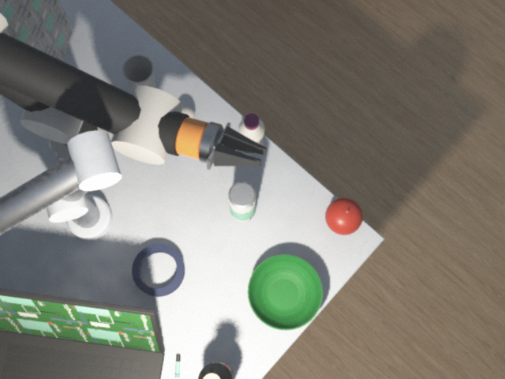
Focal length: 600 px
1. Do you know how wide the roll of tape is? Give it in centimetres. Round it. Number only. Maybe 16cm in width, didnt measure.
10
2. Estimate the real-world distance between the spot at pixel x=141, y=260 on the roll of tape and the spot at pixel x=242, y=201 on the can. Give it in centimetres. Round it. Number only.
25
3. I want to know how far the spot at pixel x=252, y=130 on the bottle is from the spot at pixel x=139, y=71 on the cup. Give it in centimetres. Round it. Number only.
32
